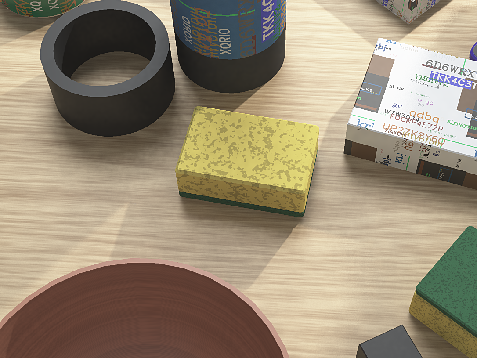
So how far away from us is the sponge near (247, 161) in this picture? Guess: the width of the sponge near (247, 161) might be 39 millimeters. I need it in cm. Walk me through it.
Real size ≈ 6.7 cm
Edge pixels: (238, 206), (254, 115)
Apparent size = sqrt((254 - 238)^2 + (206 - 115)^2) = 92 px
Focal length ≈ 840 px
Distance from the camera = focal length * real size / apparent size = 840 * 6.7 / 92 = 61.2 cm
